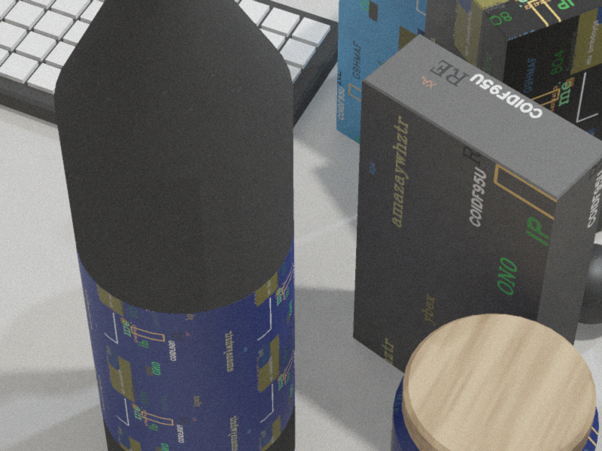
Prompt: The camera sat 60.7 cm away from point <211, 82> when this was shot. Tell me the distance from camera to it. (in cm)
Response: 60.7 cm

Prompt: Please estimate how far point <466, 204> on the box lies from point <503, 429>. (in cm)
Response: Approx. 10.2 cm

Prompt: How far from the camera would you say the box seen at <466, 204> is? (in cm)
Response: Approx. 72.5 cm

